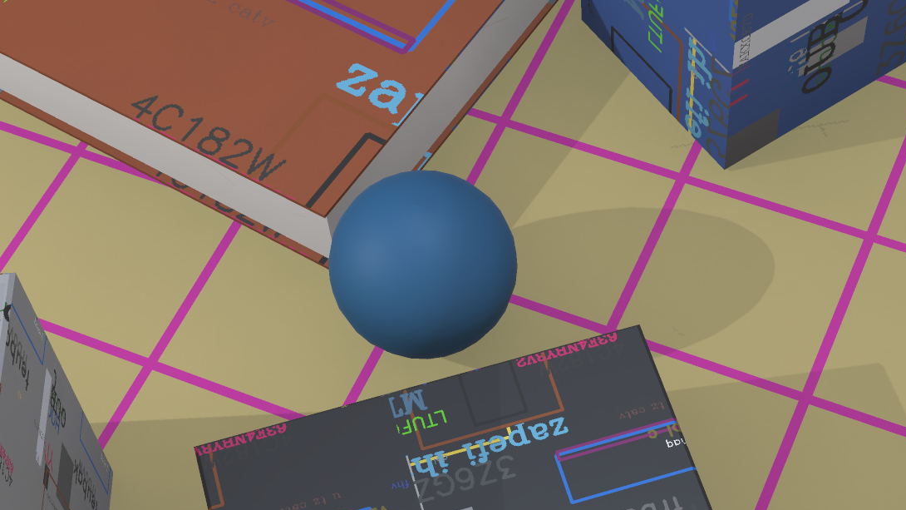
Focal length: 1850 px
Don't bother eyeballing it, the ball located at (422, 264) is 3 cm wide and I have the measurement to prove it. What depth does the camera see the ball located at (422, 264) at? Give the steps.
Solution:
Physical size = 3.0 cm (your figure)
Edges: (347, 208), (497, 321)
Size in the image = sqrt((497 - 347)**2 + (321 - 208)**2) = 188 px
Distance from the camera = focal length * physical size / size in the image = 1850 * 3.0 / 188 = 29.5 cm
